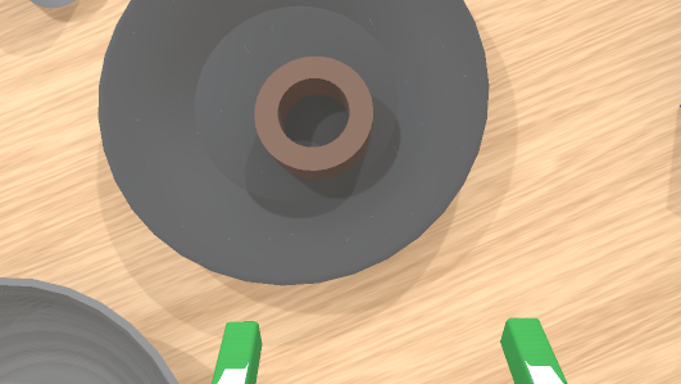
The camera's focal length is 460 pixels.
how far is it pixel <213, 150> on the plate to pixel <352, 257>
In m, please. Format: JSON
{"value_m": 0.087}
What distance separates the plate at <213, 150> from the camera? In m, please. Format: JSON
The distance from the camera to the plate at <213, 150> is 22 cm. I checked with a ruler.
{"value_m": 0.22}
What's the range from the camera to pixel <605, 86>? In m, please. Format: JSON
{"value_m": 0.221}
